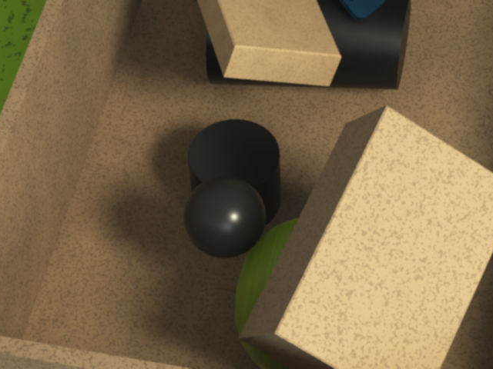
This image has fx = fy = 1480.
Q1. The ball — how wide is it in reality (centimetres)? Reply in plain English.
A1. Close to 3.9cm.

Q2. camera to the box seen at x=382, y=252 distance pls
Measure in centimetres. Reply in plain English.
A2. It's roughly 63.4cm from the lens.

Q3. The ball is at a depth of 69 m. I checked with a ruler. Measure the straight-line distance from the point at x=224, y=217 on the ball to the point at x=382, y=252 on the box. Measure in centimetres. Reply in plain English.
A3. Around 9.1cm.

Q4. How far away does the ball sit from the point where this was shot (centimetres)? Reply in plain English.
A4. 69 m can't be right. It looks like about 69.3cm.

